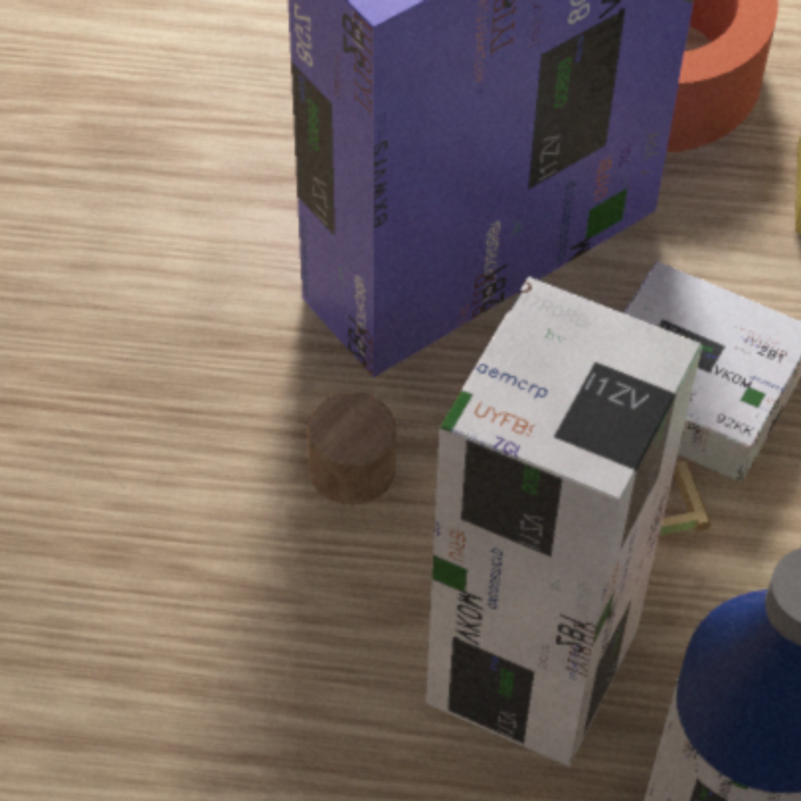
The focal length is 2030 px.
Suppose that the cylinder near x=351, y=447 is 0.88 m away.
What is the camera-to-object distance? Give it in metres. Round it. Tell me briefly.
The cylinder near x=351, y=447 has a depth from the camera of 0.88 m.
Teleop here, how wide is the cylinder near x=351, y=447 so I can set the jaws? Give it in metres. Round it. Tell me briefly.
Measured across, the cylinder near x=351, y=447 comes to 0.04 m.
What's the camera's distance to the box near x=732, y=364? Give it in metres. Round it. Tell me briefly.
Seen from the camera, the box near x=732, y=364 lies at a depth of 0.91 m.
